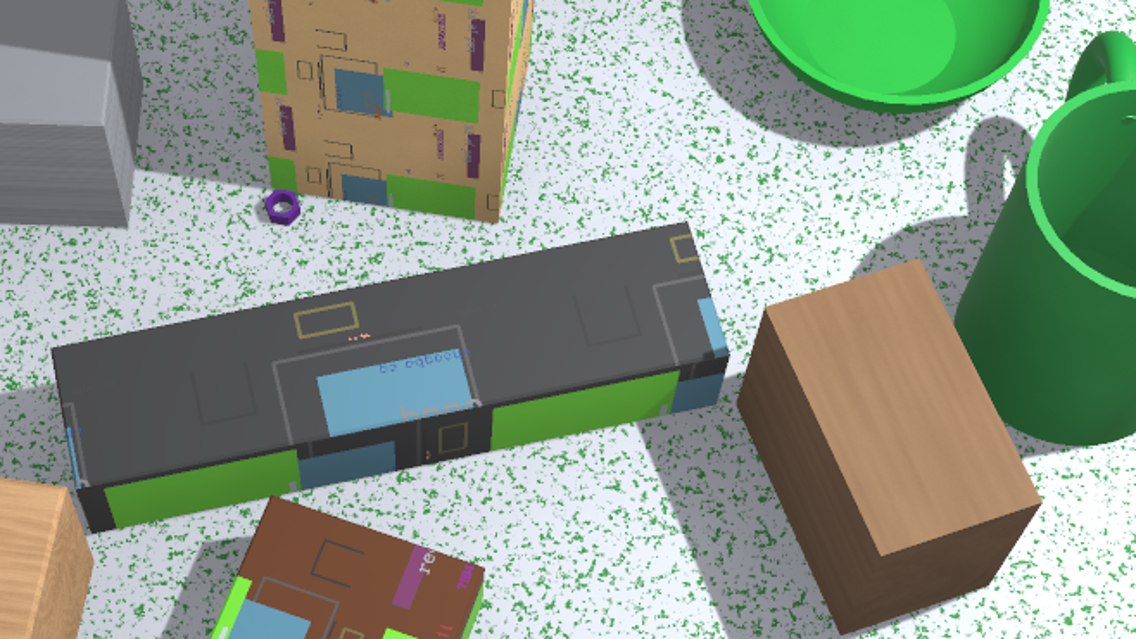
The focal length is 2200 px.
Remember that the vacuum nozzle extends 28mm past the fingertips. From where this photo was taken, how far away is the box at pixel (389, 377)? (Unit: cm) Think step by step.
Physical size ≈ 18.8 cm
Opposite edges: (67, 441), (716, 311)
Size in the image = sqrt((716 - 67)^2 + (441 - 311)^2) = 662 px
Depth = focal length * physical size / size in the image = 2200 * 18.8 / 662 = 62.5 cm
